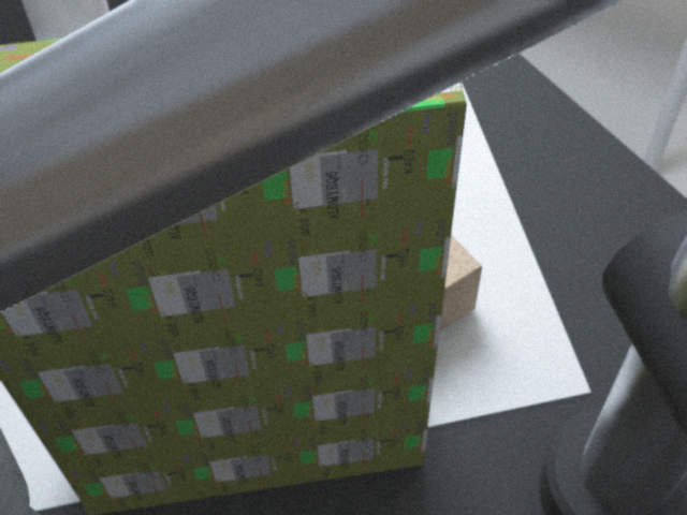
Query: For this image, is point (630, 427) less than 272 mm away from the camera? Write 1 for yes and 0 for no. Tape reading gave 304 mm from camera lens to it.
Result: 0
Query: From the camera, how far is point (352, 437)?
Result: It's 355 mm away.
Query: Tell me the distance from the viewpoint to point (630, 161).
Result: That's 482 mm.
